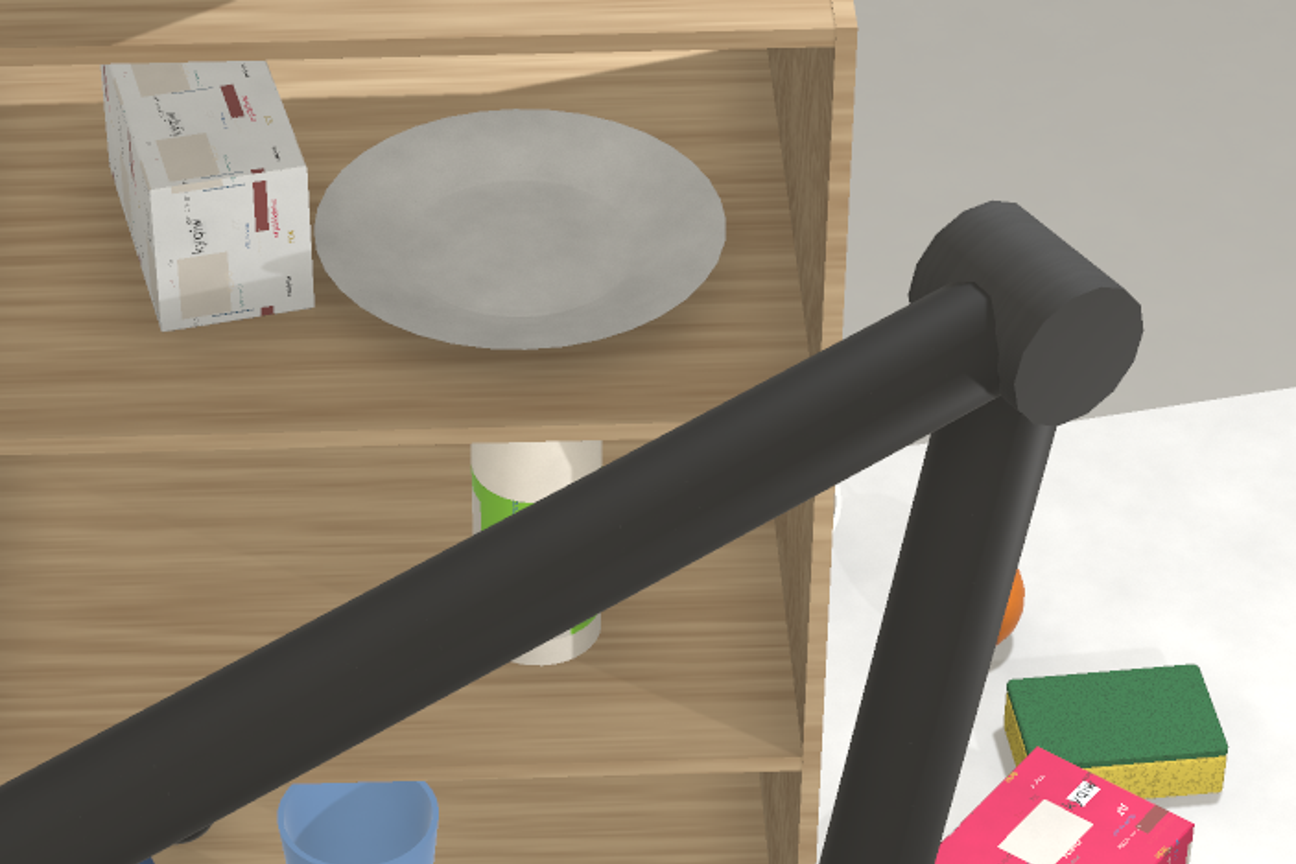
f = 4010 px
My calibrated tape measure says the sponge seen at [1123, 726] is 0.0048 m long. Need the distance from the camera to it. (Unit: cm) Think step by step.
0.0048 m can't be right, so I'll go by the picture.
Physical size ~ 10.7 cm
Edge pixels: (1009, 745), (1220, 727)
Size in the image = sqrt((1220 - 1009)**2 + (745 - 727)**2) = 212 px
Depth = focal length * physical size / size in the image = 4010 * 10.7 / 212 = 202.4 cm
